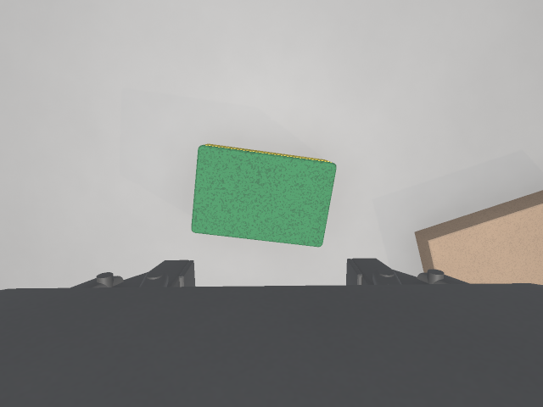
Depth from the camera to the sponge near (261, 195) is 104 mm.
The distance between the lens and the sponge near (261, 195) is 104 mm.
